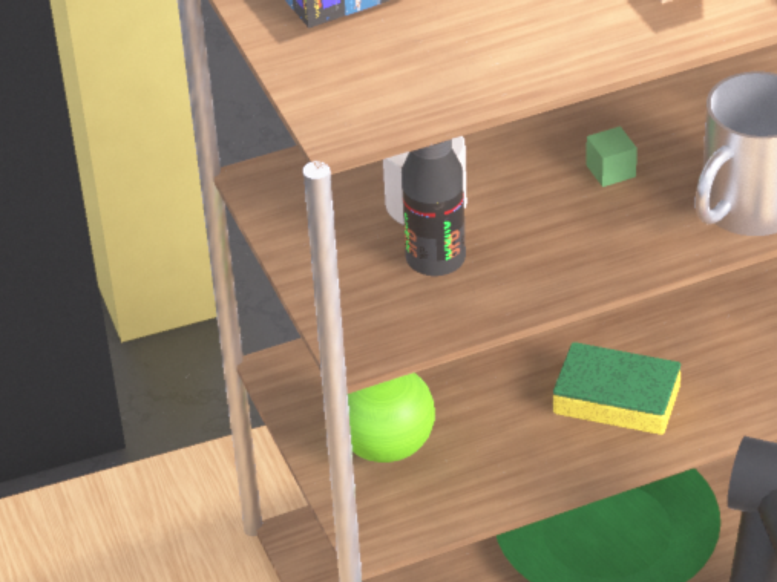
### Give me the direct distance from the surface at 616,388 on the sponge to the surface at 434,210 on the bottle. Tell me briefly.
My estimate is 0.28 metres.

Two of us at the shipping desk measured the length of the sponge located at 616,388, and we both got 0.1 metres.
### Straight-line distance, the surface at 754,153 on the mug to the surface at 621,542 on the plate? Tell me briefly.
It comes to 0.52 metres.

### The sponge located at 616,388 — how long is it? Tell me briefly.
Using the given value, 0.1 metres.

